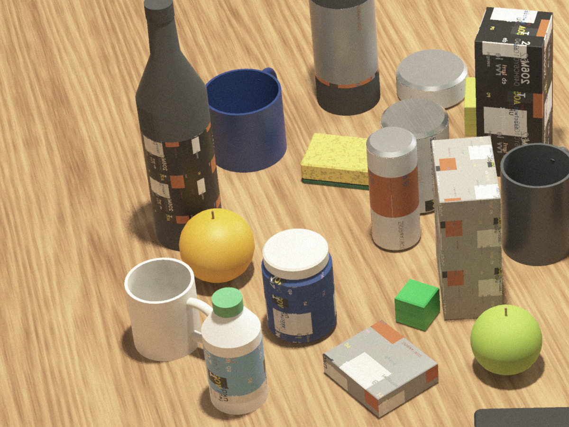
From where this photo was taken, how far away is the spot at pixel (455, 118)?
about 238 centimeters
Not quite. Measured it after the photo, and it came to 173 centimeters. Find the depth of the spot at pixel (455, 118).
173 centimeters
